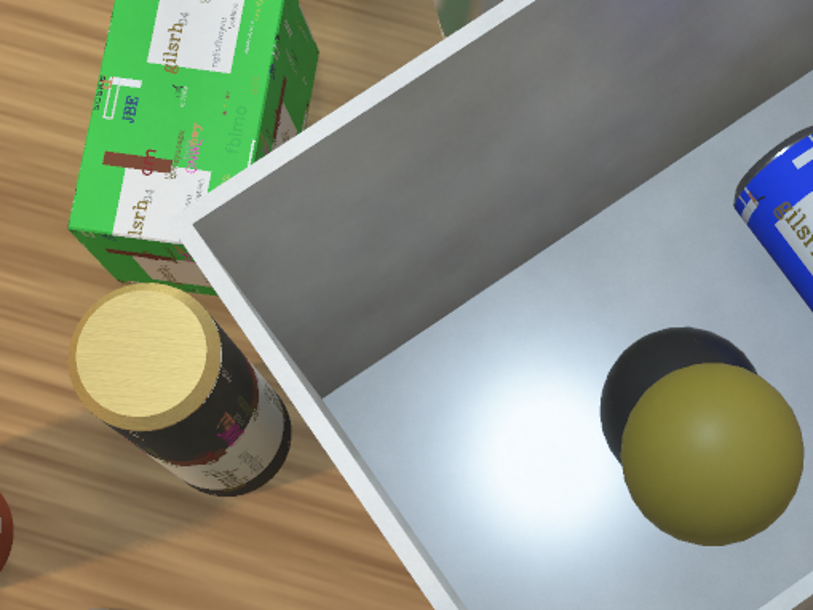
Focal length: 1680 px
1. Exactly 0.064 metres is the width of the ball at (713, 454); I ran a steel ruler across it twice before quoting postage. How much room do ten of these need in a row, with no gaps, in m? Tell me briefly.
Going by the figure you gave, it's 0.64 metres.
